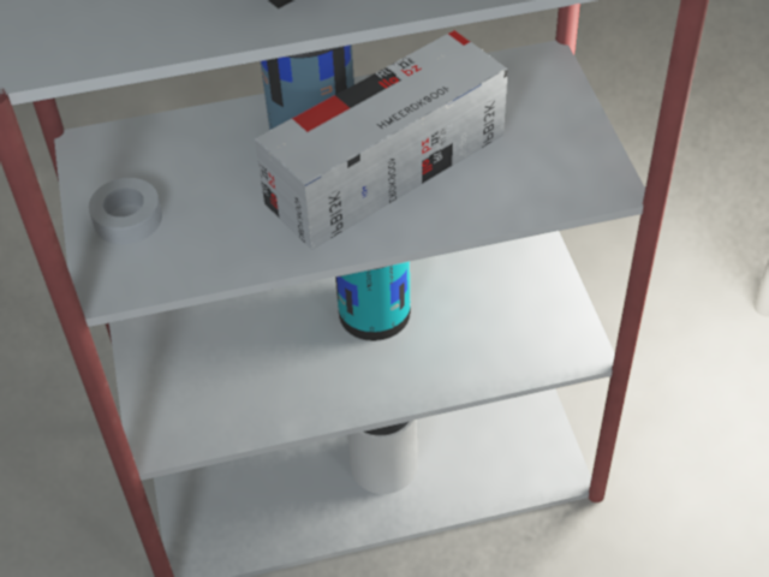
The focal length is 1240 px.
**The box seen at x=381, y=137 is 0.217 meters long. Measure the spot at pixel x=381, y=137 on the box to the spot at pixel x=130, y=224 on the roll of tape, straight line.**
0.206 meters.

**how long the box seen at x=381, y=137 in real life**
0.217 meters.

